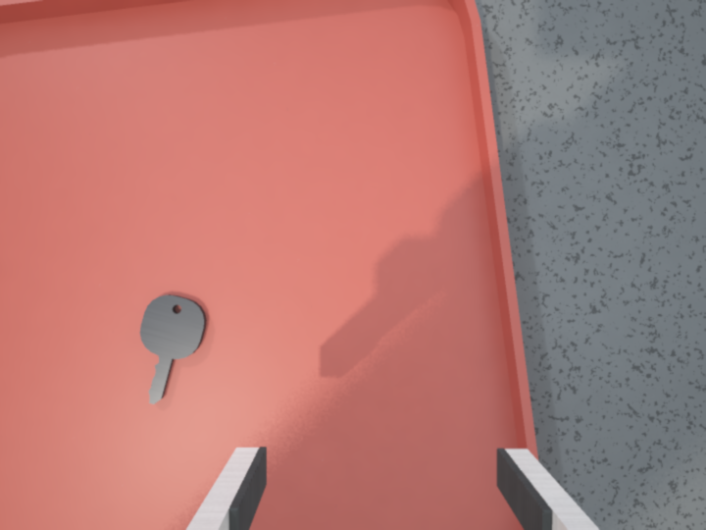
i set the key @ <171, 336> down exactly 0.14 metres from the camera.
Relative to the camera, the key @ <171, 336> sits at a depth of 0.14 metres.
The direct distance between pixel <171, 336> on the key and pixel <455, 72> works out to 0.129 metres.
